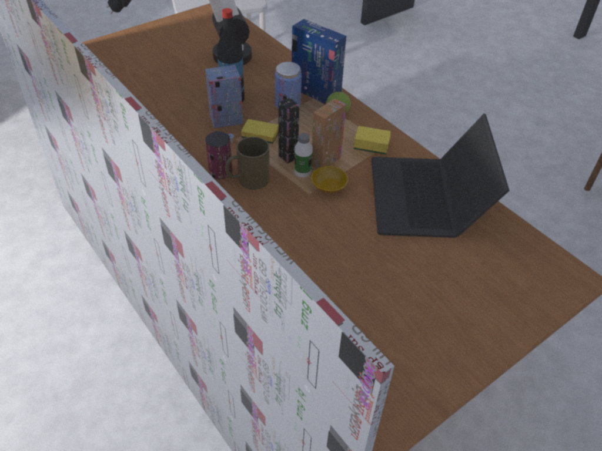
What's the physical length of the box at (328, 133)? 0.18m.
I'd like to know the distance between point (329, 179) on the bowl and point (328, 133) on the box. 0.13m.
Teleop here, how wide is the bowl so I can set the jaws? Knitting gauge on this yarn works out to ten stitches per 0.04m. 0.1m.
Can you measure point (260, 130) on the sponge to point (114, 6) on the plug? 0.6m.
